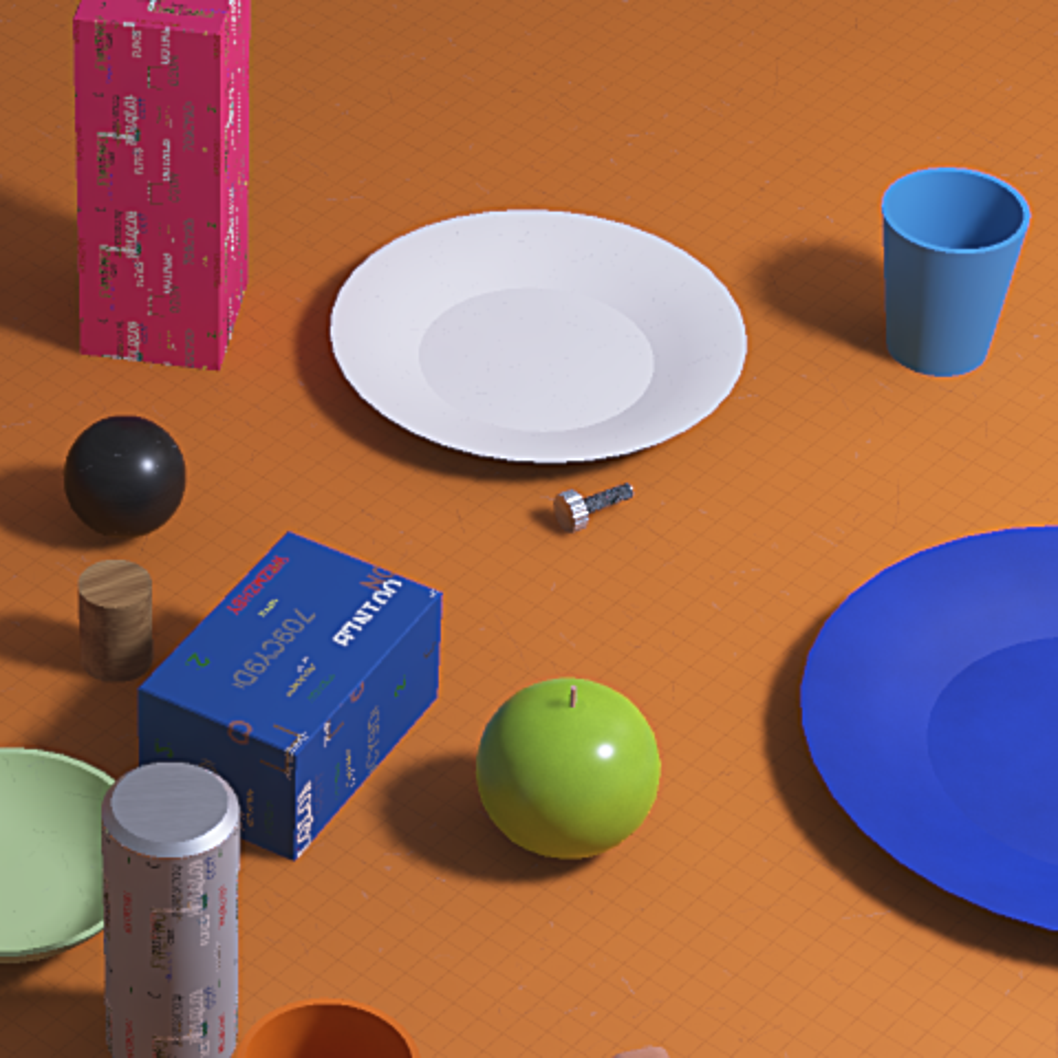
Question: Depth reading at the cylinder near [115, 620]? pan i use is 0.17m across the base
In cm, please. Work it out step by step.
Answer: Actual size ≈ 5.4 cm
Edges: (114, 560), (114, 682)
Size in the image = 682 - 560 = 122 px
Focal length ≈ 4280 px
Depth = focal length × actual size / size in the image = 4280 × 5.4 / 122 = 189.4 cm
